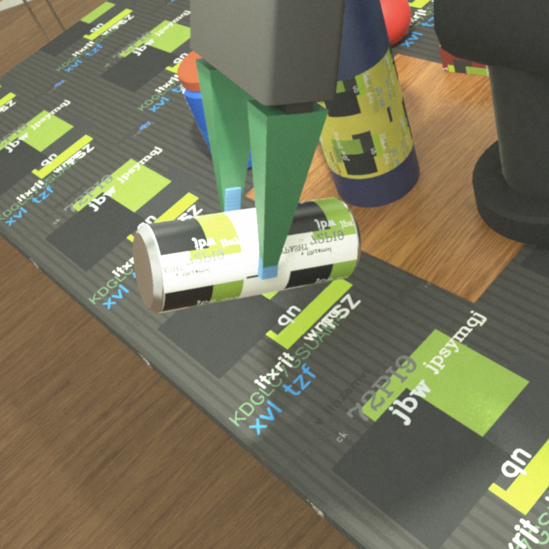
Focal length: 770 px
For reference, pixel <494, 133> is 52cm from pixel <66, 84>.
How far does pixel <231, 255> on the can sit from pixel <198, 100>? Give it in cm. 31.8cm
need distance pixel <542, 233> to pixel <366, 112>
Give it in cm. 14.4cm
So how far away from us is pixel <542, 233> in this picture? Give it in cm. 51.6cm
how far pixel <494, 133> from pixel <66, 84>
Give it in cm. 52cm
